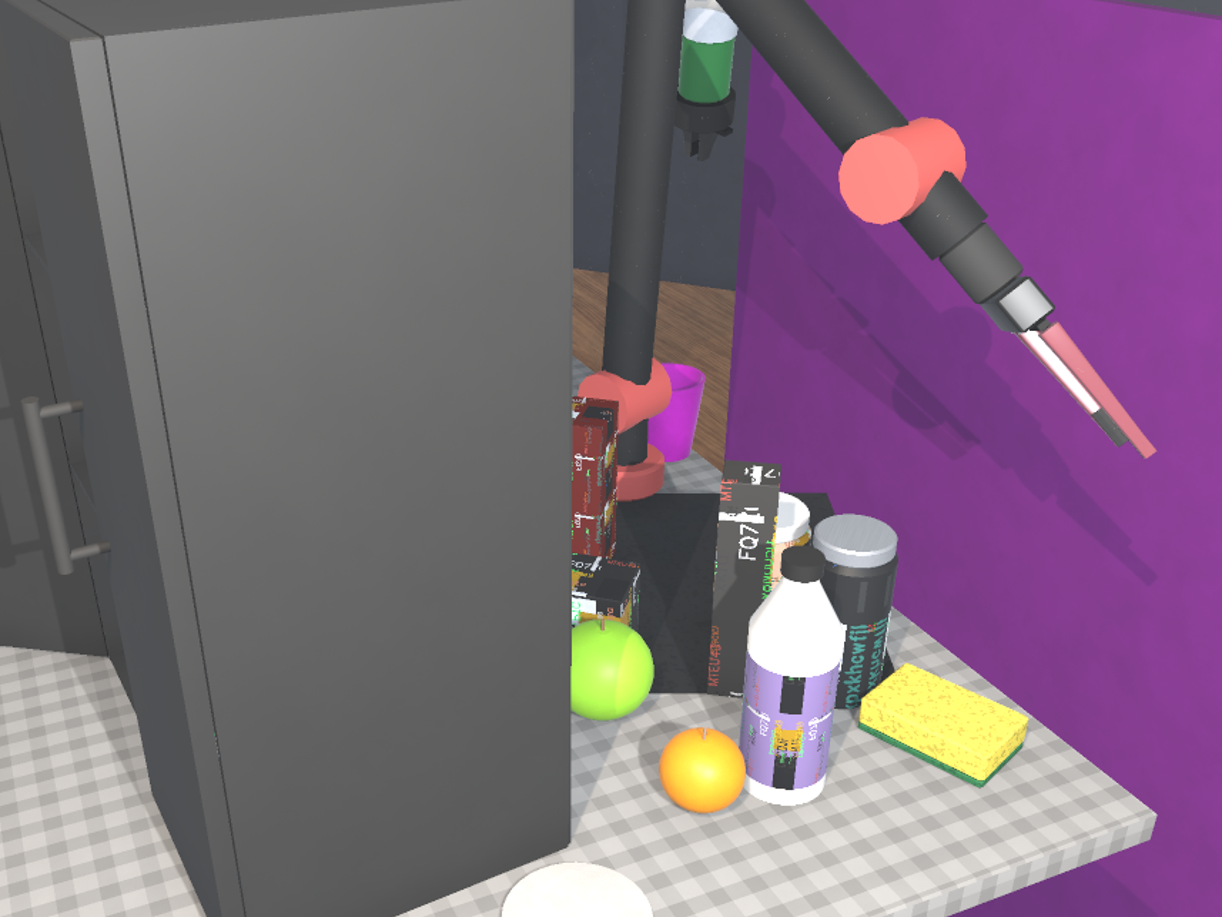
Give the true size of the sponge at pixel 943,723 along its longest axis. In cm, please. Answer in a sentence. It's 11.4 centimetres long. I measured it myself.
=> Along its longest axis, the sponge at pixel 943,723 measures 11.4 centimetres.
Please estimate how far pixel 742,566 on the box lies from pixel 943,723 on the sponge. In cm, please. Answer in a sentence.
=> In the real scene, pixel 742,566 on the box and pixel 943,723 on the sponge are separated by 19.5 centimetres, point to point.
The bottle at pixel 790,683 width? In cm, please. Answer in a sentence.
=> Width-wise, the bottle at pixel 790,683 comes in at 6.4 centimetres.
